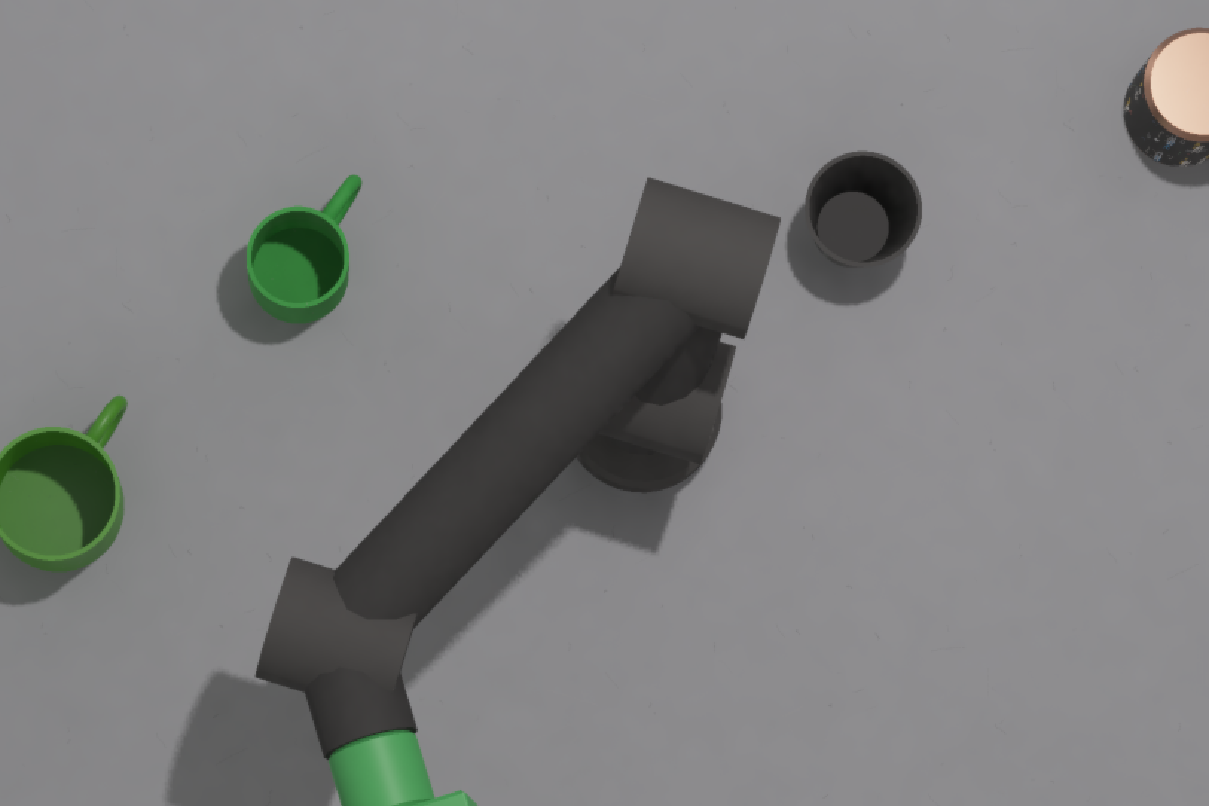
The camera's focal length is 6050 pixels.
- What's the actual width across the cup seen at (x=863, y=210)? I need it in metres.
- 0.08 metres
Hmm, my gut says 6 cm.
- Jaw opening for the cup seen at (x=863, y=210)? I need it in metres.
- 0.08 metres
